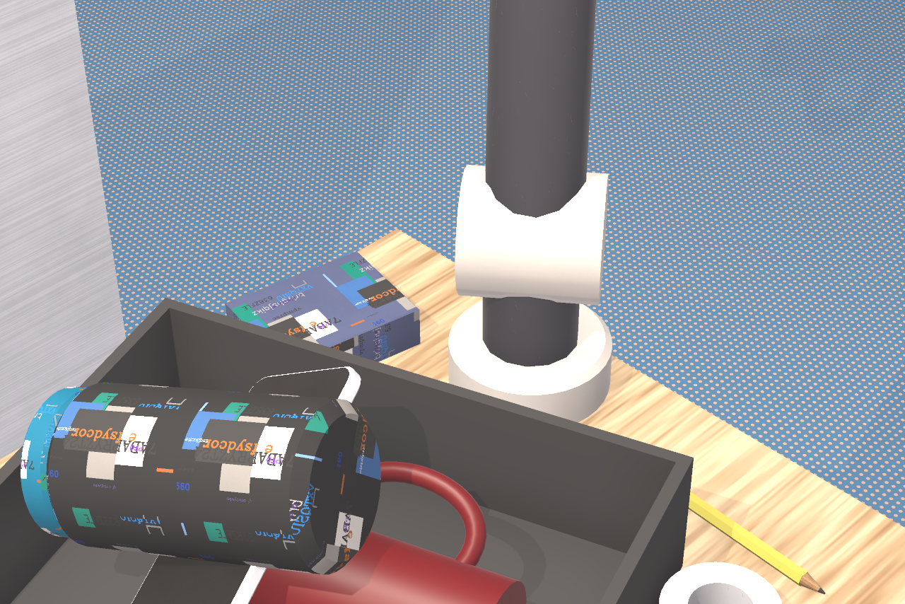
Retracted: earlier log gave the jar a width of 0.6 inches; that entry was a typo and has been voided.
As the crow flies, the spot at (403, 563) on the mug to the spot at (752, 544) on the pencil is 7.8 inches.
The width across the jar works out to 3 inches.
